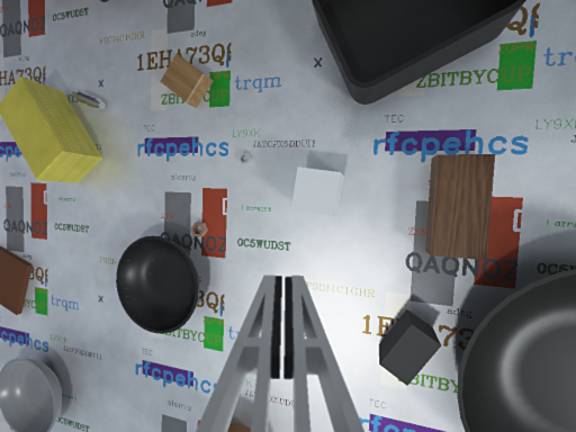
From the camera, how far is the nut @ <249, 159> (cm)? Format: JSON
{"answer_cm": 25.2}
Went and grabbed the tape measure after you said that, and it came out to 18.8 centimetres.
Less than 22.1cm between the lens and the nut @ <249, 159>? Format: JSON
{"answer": true}
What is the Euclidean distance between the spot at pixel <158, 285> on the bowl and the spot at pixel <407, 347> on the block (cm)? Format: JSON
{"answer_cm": 17.3}
